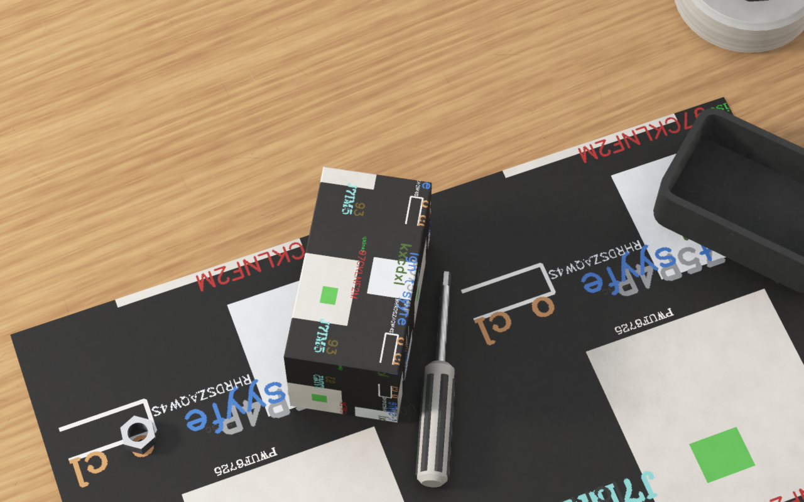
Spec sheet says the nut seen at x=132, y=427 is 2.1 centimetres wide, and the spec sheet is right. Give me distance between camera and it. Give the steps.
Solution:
Actual span = 2.1 cm (your figure)
Endpoints: (122, 438), (154, 431)
Apparent span = √((154 - 122)² + (438 - 431)²) = 33 px
Focal length ≈ 1840 px
Depth = focal length · actual span / apparent span = 1840 · 2.1 / 33 = 117.1 cm
